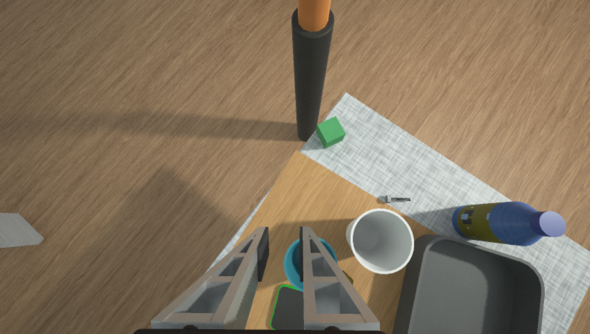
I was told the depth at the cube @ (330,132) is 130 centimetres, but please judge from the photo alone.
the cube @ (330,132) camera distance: 42.9 centimetres
